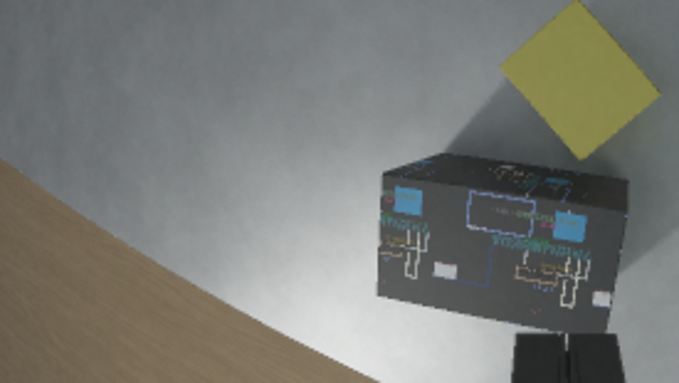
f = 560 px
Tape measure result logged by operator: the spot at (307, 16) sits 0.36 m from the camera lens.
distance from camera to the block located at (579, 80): 0.22 m
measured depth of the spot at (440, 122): 0.33 m
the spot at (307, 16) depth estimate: 0.36 m
